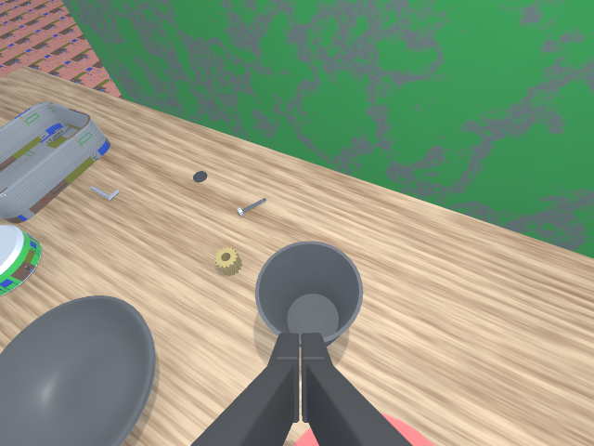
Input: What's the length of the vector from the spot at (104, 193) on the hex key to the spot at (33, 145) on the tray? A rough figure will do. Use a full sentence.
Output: Going straight from the spot at (104, 193) on the hex key to the spot at (33, 145) on the tray covers 20 cm.
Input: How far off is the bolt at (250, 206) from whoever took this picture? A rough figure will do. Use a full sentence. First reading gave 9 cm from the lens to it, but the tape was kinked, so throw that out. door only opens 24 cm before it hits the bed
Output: In camera coordinates, the bolt at (250, 206) has a depth of 38 cm.
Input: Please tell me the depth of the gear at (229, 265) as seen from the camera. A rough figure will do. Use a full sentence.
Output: The distance from the camera to the gear at (229, 265) is 32 cm.
